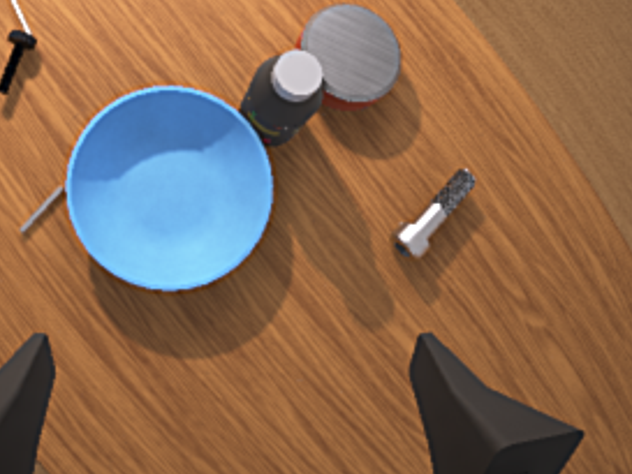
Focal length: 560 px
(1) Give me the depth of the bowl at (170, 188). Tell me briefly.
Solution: 406 mm.
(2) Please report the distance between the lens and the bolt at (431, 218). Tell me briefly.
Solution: The bolt at (431, 218) sits about 439 mm away.
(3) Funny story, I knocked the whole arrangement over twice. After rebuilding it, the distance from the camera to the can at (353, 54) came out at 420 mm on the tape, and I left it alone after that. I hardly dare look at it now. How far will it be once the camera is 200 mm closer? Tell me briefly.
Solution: That comes to 220 mm.
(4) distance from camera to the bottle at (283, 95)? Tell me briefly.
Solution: 342 mm from the camera.
